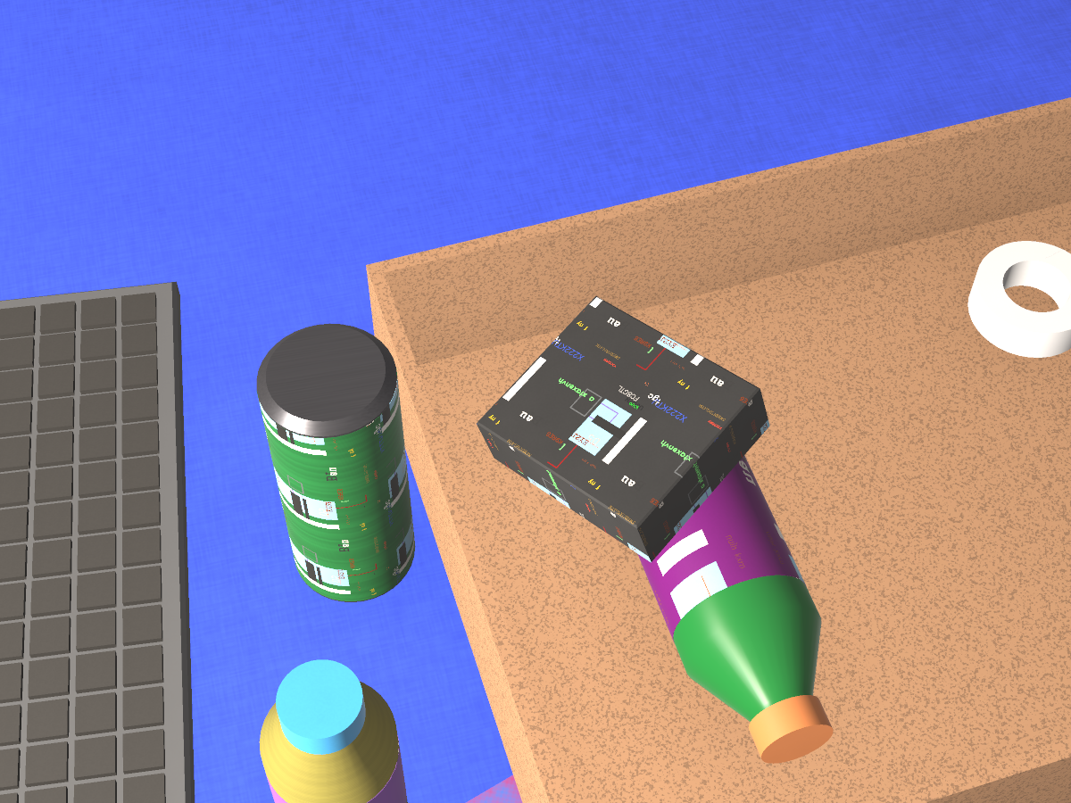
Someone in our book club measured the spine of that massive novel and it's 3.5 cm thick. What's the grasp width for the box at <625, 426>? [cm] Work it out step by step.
Distance from the camera ~ 68.6 cm
Edges: (534, 361), (718, 484)
Size in pixels = sqrt((718 - 534)**2 + (484 - 361)**2) = 221 px
Focal length ~ 1680 px
Physical size = distance from the camera * size in pixels / focal length = 68.6 * 221 / 1680 = 9.0 cm
